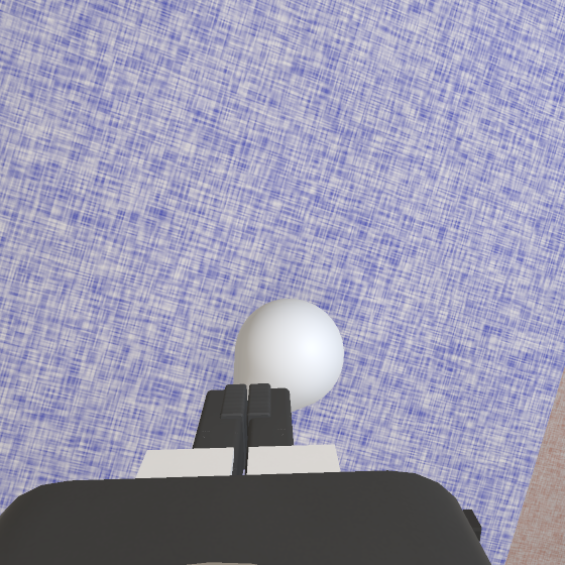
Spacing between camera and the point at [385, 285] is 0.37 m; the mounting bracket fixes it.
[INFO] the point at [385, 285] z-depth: 0.37 m.
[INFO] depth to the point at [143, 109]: 0.335 m.
